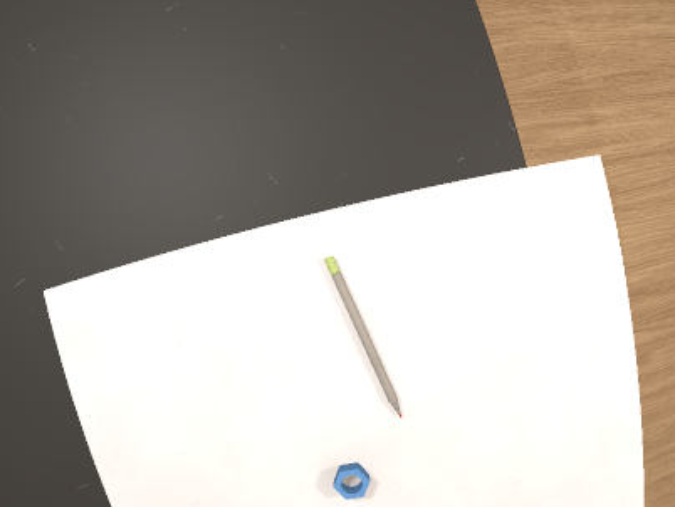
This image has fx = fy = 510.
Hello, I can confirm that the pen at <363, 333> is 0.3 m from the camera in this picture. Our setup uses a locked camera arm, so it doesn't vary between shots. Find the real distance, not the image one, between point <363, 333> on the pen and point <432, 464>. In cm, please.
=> 10 cm
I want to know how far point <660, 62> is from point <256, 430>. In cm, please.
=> 116.8 cm
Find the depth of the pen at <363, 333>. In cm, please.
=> 30 cm
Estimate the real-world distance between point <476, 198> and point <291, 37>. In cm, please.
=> 15.6 cm
